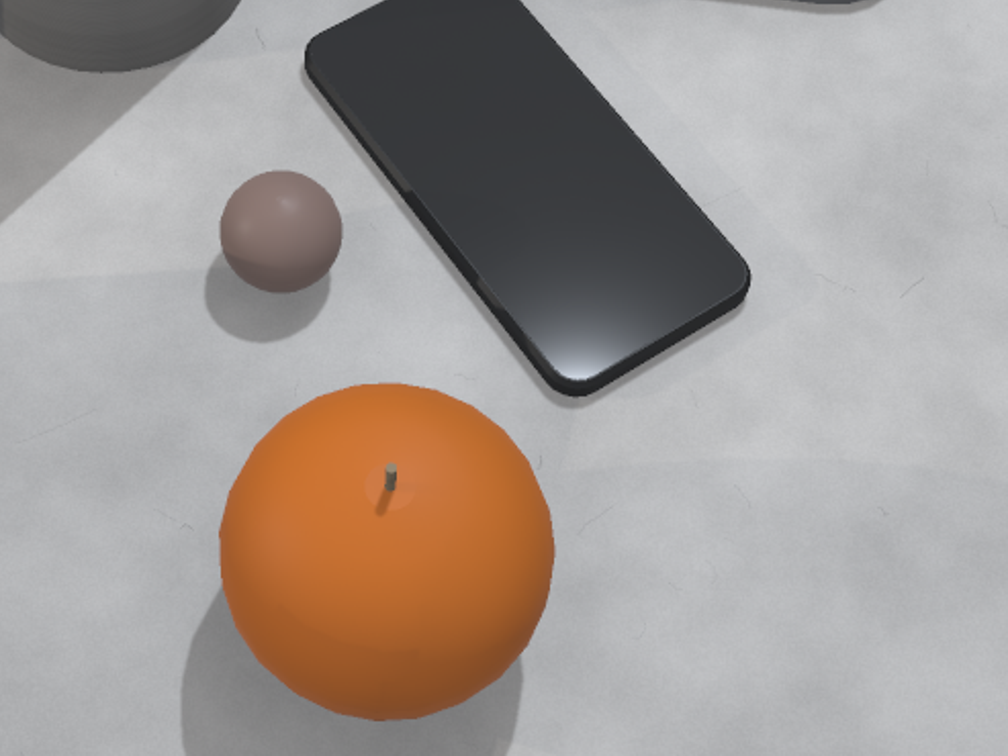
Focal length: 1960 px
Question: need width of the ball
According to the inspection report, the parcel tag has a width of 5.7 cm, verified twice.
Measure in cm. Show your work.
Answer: Depth ≈ 54.1 cm
Edges: (238, 189), (324, 275)
Size in the image = sqrt((324 - 238)^2 + (275 - 189)^2) = 122 px
Physical size = depth * size in the image / focal length = 54.1 * 122 / 1960 = 3.4 cm
